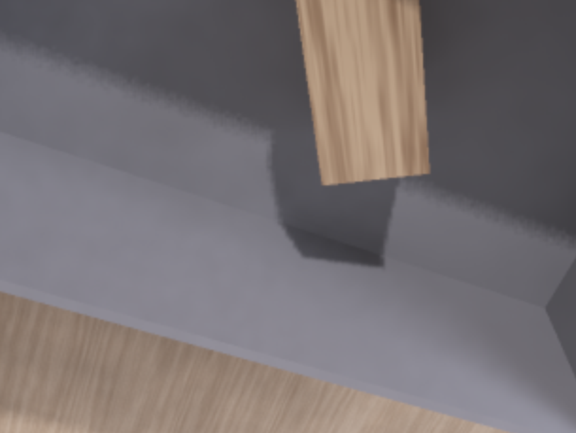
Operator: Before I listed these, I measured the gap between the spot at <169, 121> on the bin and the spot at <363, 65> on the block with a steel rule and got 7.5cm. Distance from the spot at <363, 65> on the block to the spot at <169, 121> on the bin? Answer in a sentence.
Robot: It's 7.5cm.
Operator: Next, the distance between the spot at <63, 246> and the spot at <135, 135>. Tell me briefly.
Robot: Straight line: 5.1cm.
